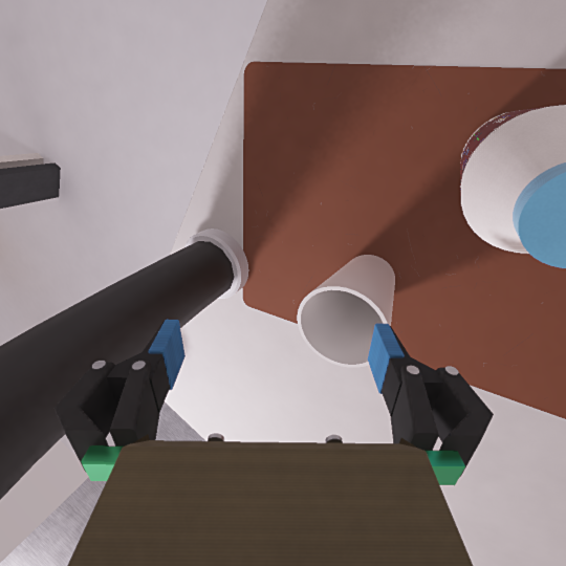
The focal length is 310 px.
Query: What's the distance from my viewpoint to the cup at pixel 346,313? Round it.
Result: 31 cm
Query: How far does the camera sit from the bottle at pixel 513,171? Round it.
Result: 11 cm
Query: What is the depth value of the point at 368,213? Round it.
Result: 29 cm
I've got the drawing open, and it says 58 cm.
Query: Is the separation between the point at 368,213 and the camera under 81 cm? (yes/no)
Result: Yes
